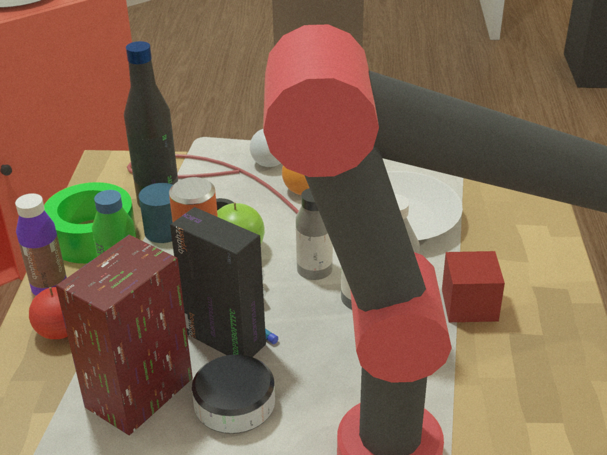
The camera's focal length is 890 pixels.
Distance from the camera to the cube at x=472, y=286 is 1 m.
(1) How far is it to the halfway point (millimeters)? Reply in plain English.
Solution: That comes to 500 millimeters.
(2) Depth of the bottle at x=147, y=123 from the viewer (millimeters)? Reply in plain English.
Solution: Depth: 1136 millimeters.
